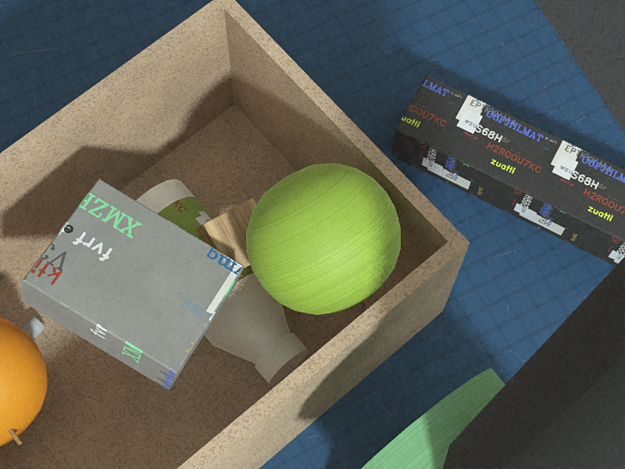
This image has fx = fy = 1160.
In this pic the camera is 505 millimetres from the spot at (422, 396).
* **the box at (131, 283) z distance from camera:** 433 millimetres.
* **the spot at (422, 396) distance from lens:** 505 millimetres.
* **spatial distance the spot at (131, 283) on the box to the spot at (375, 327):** 93 millimetres.
